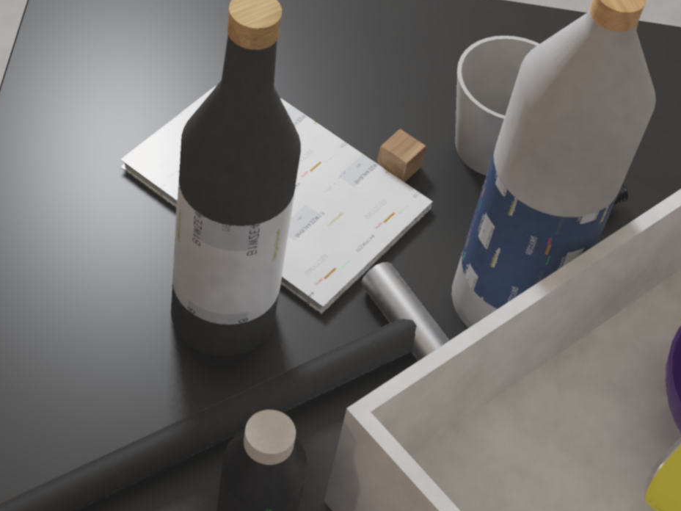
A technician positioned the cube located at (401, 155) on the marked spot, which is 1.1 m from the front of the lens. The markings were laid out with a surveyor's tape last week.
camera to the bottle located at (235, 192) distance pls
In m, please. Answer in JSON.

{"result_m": 0.864}

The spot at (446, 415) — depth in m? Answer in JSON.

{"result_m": 0.959}

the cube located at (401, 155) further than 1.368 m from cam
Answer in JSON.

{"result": false}

